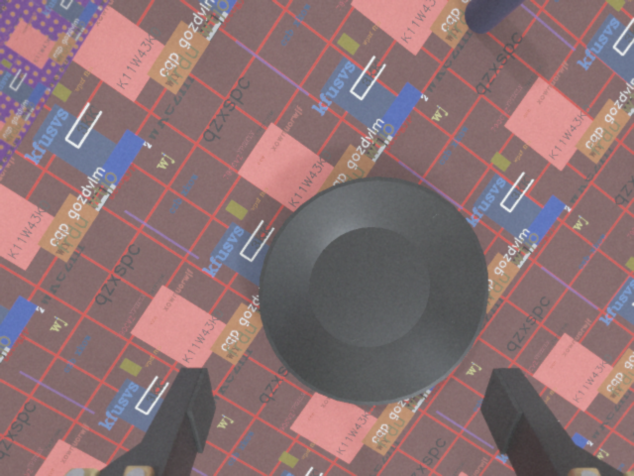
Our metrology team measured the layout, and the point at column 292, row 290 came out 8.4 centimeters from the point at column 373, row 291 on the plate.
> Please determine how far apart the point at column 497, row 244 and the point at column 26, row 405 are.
around 51.2 centimeters
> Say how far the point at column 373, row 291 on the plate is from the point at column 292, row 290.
8.4 centimeters
